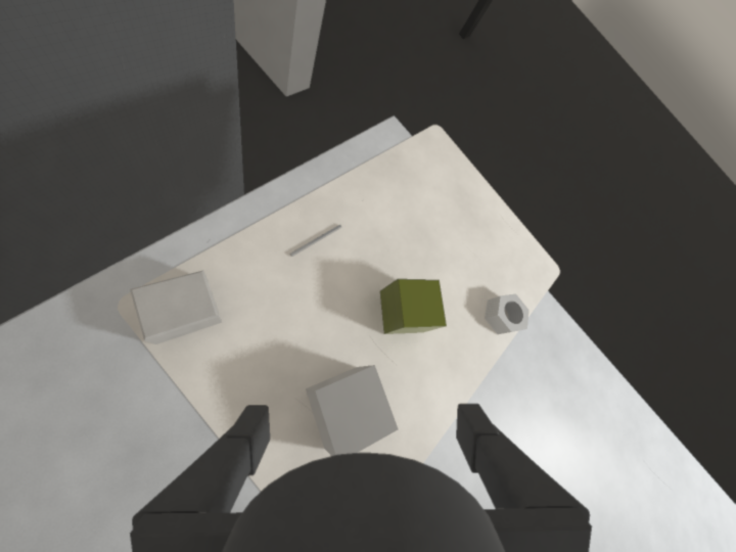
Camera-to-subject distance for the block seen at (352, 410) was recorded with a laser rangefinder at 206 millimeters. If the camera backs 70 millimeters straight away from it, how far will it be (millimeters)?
276
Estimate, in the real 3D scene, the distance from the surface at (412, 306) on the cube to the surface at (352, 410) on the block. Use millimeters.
94
